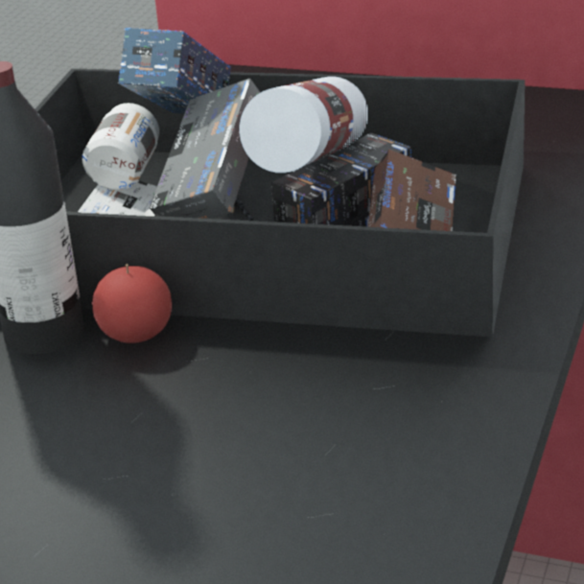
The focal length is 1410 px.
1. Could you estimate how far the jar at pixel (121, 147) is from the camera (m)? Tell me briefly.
Its depth is about 1.64 metres.
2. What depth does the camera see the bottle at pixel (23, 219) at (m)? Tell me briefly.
Roughly 1.41 metres from the viewpoint.
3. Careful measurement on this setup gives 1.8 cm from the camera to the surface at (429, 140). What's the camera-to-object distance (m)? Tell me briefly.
It looks closer to 1.81 metres, so I'd double-check that 1.8 cm.
